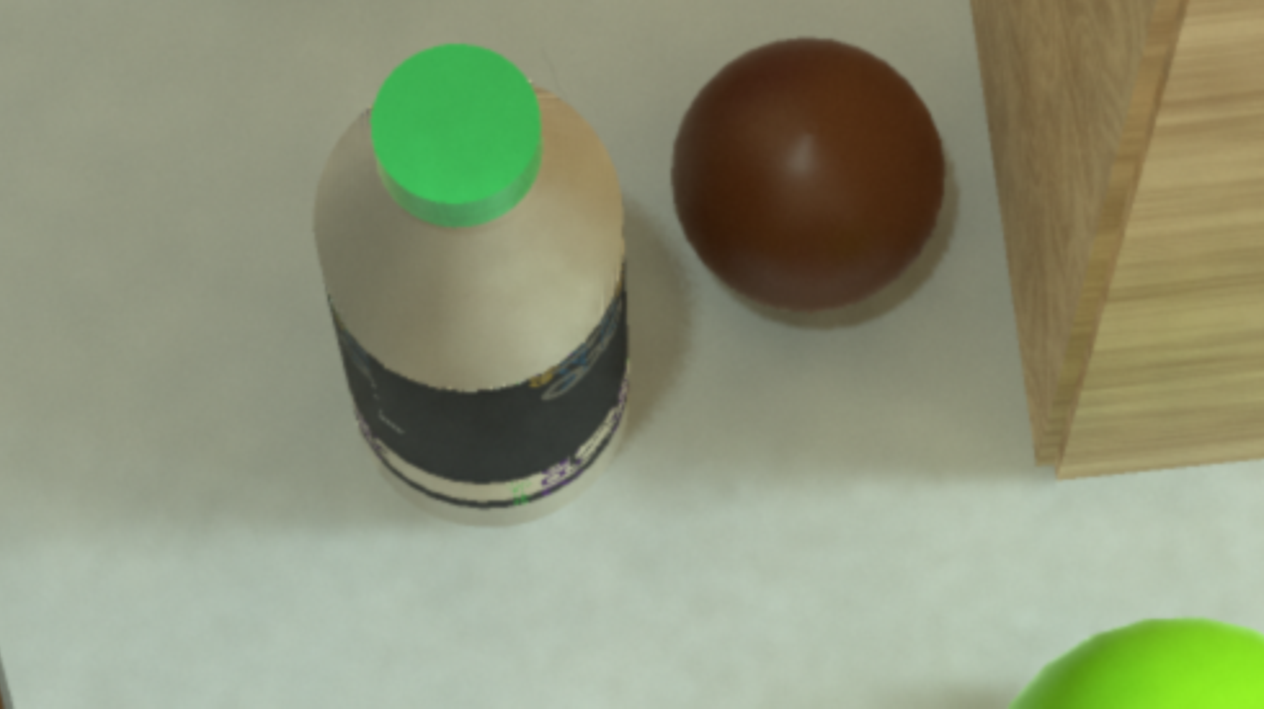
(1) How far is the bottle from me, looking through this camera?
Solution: Looks like 0.824 meters.
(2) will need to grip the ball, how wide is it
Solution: I'd say 0.055 meters.
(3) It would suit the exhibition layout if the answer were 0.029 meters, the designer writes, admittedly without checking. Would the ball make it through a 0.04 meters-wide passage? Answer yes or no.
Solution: no
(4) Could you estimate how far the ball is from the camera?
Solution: Roughly 0.913 meters.
